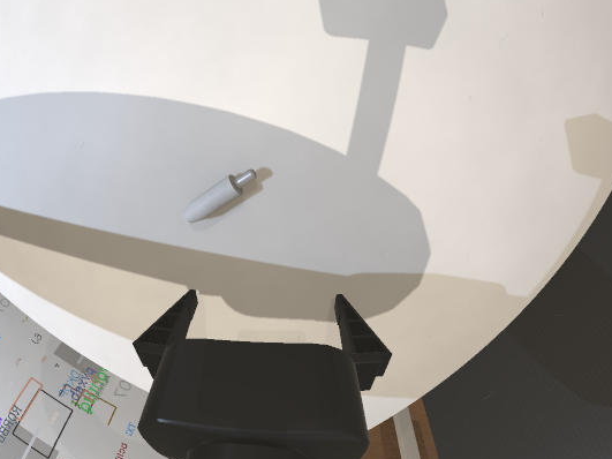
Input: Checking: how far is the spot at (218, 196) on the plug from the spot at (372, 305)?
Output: approx 0.116 meters
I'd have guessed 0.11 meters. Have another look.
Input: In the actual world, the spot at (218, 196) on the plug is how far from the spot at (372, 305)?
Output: 0.116 meters
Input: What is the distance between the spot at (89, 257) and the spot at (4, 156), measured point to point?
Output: That's roughly 0.108 meters.
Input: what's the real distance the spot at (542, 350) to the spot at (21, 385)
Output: roughly 0.879 meters
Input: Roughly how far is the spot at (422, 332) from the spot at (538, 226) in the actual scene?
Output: About 0.114 meters.
